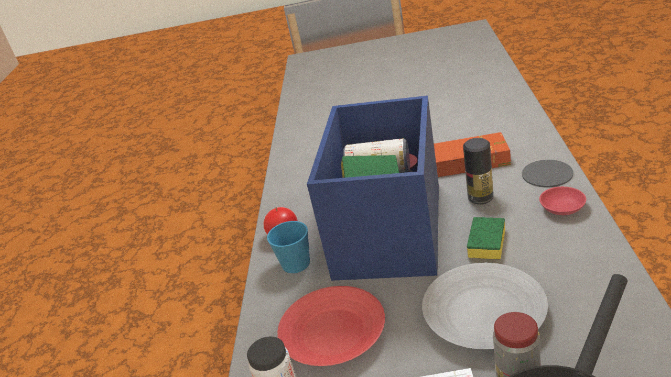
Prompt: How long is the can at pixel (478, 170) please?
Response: 0.14 metres

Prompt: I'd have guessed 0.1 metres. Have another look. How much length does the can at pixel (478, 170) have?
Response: 0.14 metres

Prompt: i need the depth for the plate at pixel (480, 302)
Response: 1.069 metres

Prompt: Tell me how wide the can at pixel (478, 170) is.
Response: 0.05 metres

